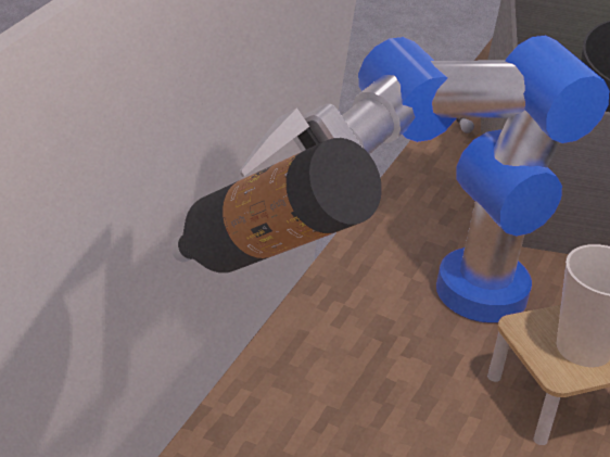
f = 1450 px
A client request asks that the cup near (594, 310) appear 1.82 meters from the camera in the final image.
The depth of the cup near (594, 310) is 1.55 meters.
